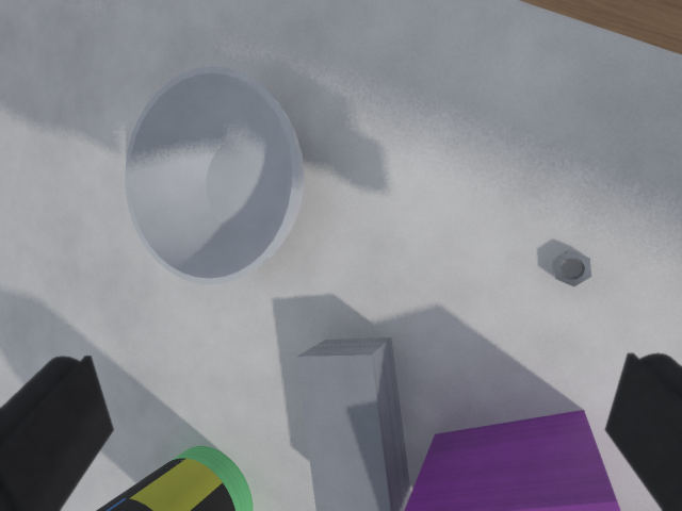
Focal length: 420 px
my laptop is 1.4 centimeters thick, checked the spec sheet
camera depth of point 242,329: 24 centimeters
